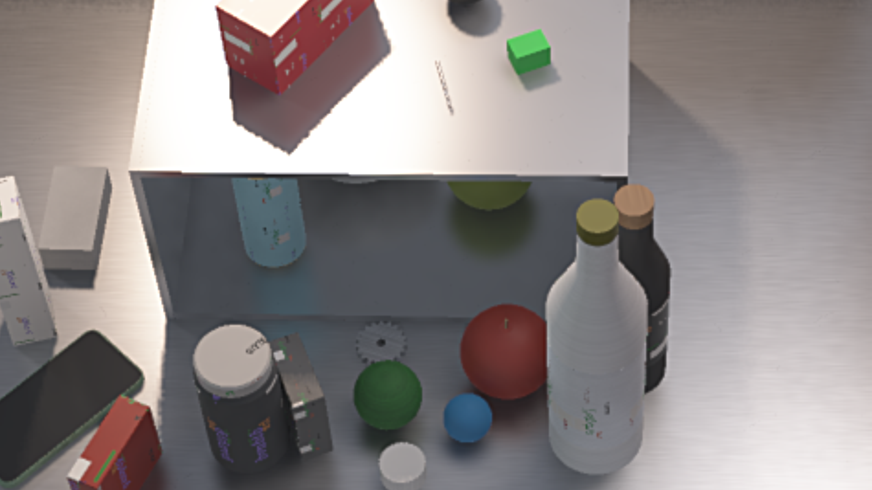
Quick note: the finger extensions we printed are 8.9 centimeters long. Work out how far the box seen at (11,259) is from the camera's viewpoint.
198 centimeters.
